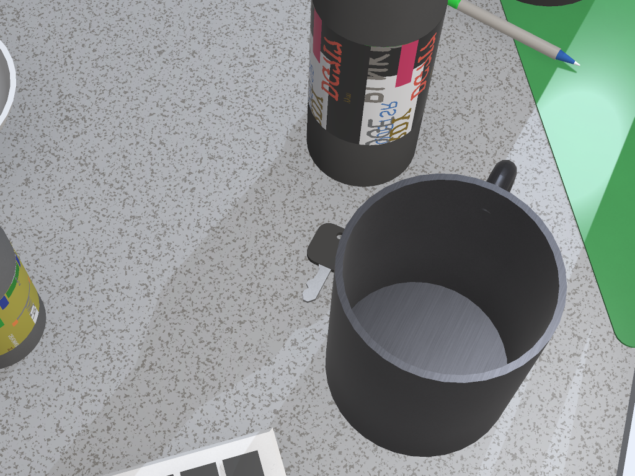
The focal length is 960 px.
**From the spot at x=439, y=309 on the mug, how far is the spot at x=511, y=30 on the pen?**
They're about 7.2 inches apart.

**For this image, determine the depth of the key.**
It's 19 inches away.

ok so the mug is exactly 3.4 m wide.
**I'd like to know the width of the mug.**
I think there's been a mix-up: it looks like 3.4 inches, not 3.4 m.

